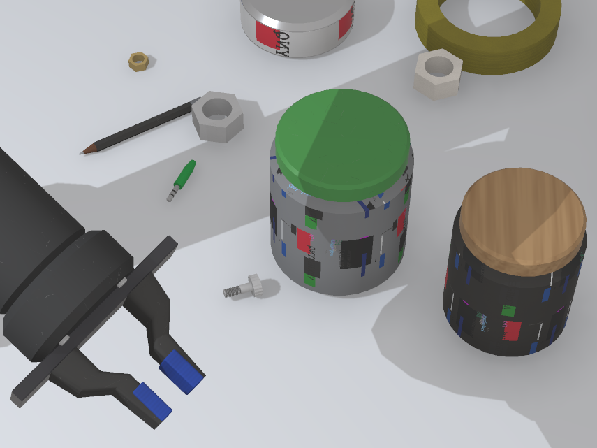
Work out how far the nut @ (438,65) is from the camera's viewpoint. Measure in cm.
107 cm
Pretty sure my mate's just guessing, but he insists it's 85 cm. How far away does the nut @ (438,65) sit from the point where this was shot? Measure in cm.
107 cm
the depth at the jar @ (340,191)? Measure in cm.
87 cm
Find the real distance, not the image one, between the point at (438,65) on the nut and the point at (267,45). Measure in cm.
13 cm
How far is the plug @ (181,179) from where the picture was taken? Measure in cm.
100 cm
